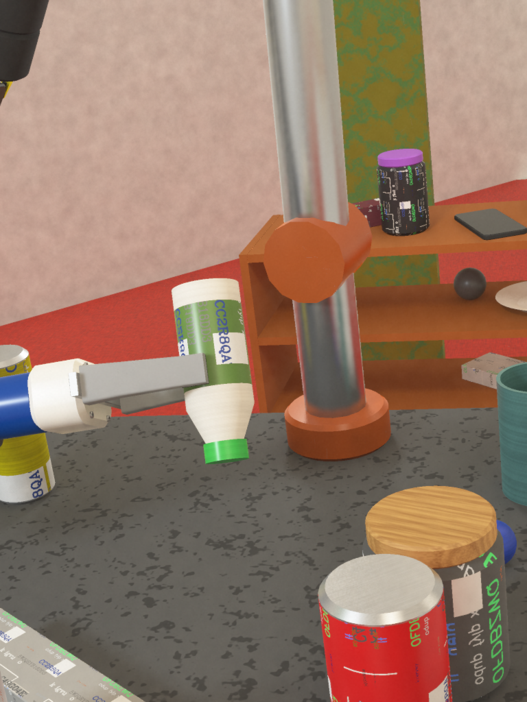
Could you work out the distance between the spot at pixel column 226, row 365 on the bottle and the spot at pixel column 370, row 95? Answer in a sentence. Taking depth into account, the spot at pixel column 226, row 365 on the bottle and the spot at pixel column 370, row 95 are 196.1 centimetres apart.
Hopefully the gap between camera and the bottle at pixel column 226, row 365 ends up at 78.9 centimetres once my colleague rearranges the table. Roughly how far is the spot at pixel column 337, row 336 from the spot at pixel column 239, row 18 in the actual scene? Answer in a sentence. As the crow flies, the spot at pixel column 337, row 336 to the spot at pixel column 239, row 18 is 352.7 centimetres.
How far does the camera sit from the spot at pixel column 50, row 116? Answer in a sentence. The distance between the lens and the spot at pixel column 50, row 116 is 402.9 centimetres.
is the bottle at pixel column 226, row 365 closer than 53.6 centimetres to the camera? No
